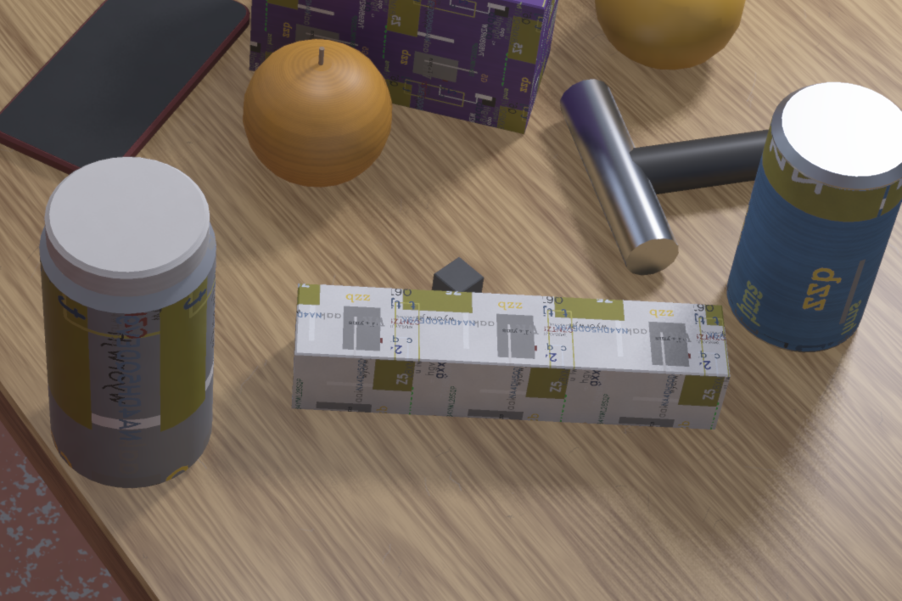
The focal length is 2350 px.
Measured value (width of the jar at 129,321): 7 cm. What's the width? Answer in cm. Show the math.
Real span = 7.0 cm (from the question)
Answer: 7.0 cm
